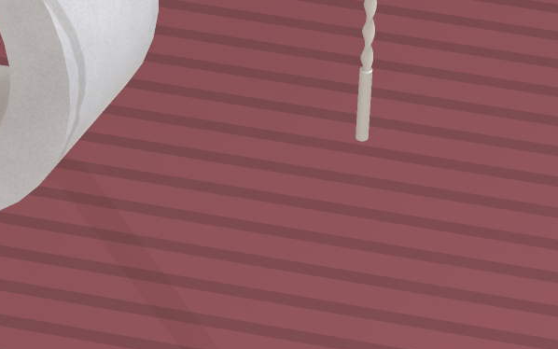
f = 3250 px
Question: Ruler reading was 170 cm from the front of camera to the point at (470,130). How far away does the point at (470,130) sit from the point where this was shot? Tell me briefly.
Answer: 170 cm, going by the figure you gave.

